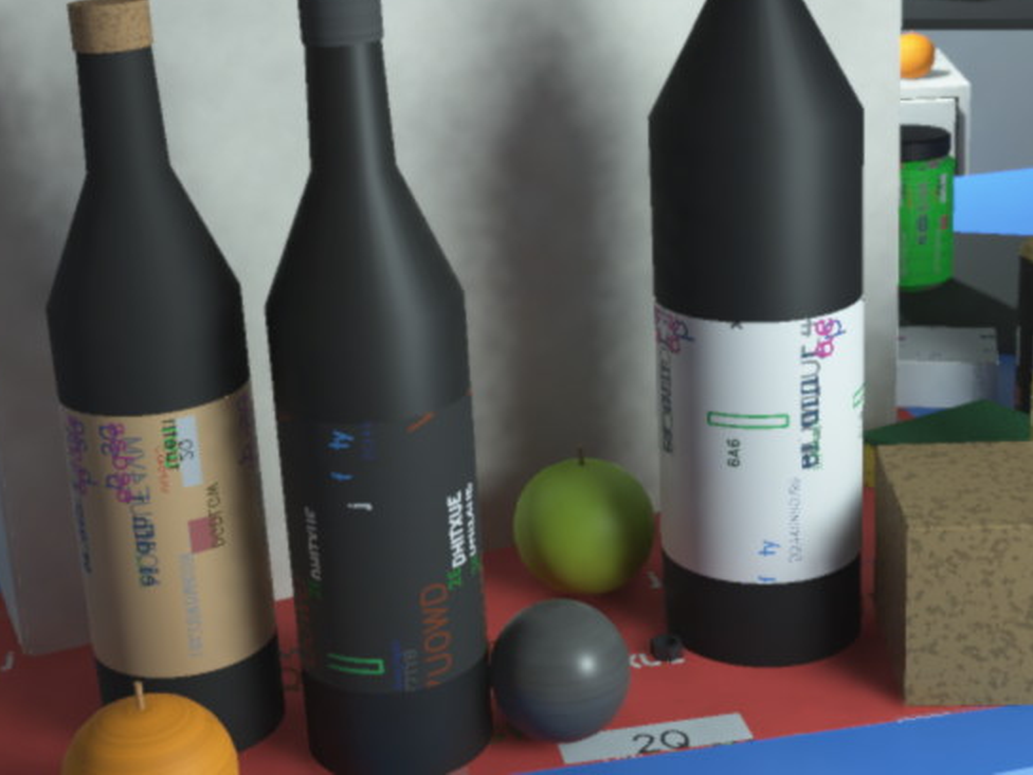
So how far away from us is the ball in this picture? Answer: 66.4cm or so.
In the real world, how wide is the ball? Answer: Around 5.4cm, I'd say.
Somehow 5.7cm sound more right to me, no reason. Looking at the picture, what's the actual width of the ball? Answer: Close to 5.4cm.
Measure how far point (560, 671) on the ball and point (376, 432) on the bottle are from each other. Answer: I get 12.2cm.
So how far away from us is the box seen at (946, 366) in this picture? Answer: Depth: 101.1cm.
